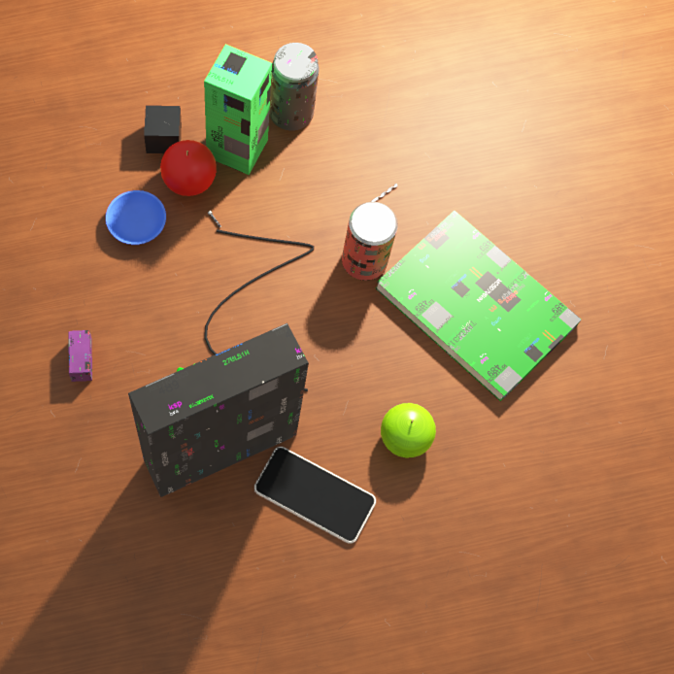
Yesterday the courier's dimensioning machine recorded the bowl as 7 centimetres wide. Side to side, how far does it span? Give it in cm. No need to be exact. 7 centimetres, as you mentioned.
